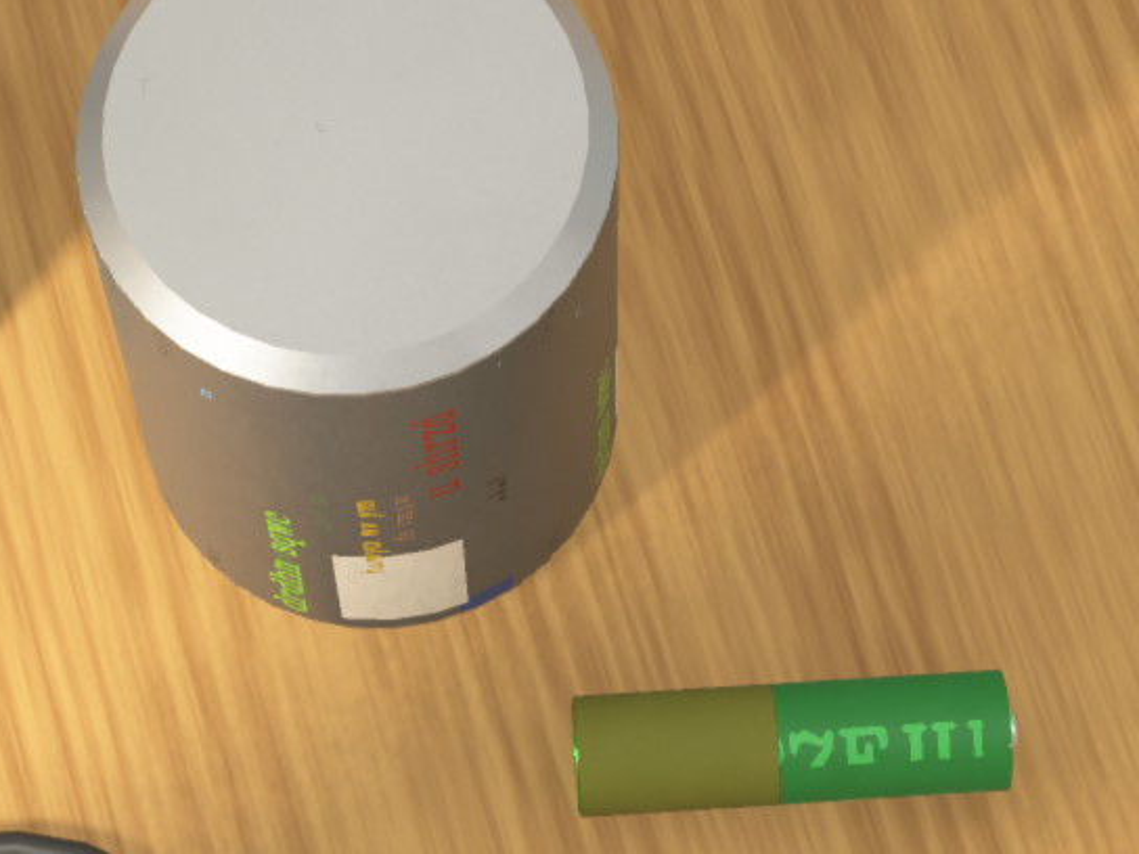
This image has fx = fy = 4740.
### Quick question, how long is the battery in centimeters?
6.6cm

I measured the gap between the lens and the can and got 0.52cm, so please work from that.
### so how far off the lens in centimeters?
0.52cm can't be right. It looks like about 63.4cm.

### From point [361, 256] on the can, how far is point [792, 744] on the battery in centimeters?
11.7cm

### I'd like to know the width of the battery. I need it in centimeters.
1.8cm

